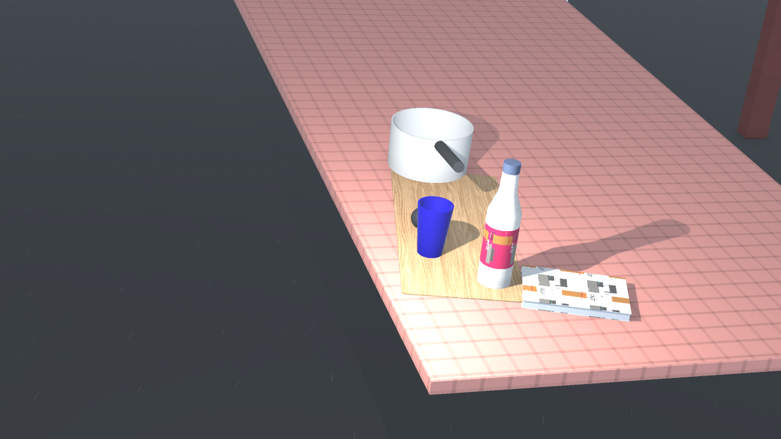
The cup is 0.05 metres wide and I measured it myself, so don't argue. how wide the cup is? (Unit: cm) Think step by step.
Real span ≈ 5.0 cm, as given
There's nothing to calculate: the width is 5.0 cm.
